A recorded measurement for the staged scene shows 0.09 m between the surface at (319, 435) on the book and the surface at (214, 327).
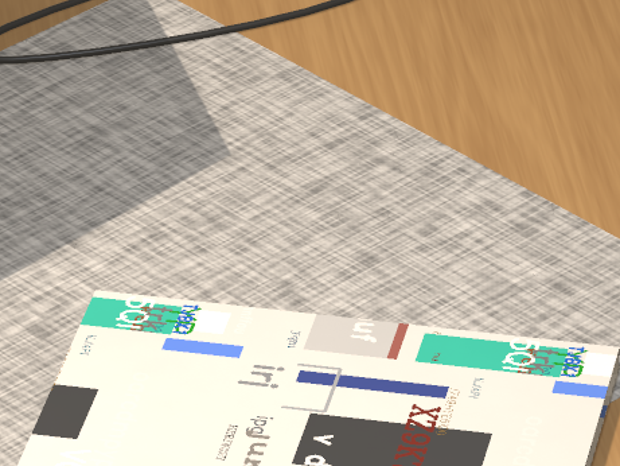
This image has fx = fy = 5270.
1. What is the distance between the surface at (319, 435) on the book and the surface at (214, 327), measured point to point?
0.09 m
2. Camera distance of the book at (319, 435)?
2.12 m
